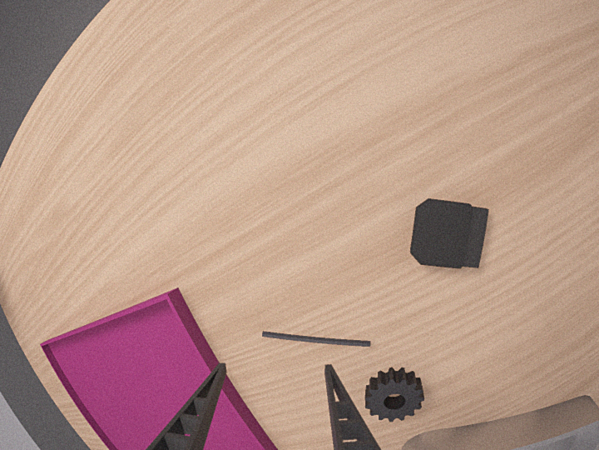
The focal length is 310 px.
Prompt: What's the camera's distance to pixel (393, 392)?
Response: 6.4 in

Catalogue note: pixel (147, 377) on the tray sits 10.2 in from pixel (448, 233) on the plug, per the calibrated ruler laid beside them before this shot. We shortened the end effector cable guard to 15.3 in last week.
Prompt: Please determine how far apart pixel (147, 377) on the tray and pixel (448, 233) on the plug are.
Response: 10.2 in

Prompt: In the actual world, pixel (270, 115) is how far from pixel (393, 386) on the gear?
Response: 6.9 in

